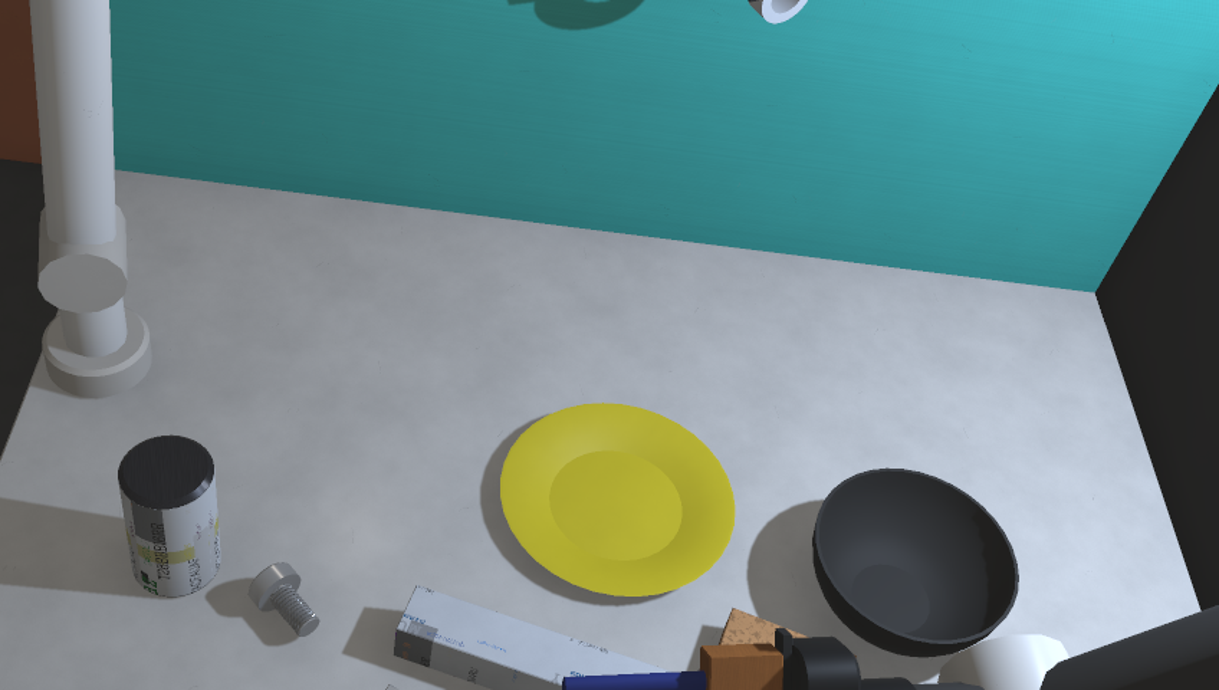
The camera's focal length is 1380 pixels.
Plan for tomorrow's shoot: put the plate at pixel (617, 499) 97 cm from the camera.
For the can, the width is 6 cm.
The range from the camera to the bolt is 104 cm.
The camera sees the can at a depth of 97 cm.
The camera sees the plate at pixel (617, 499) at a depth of 118 cm.
